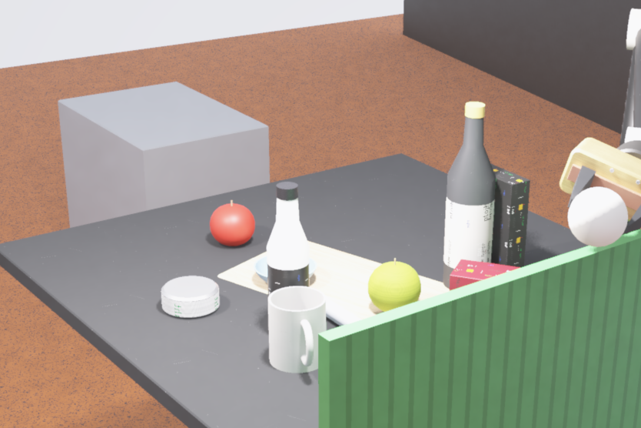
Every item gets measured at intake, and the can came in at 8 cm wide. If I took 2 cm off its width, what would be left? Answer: 6 cm.
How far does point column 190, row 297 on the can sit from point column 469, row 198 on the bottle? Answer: 43 cm.
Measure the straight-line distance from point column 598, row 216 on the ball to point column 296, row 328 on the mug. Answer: 50 cm.
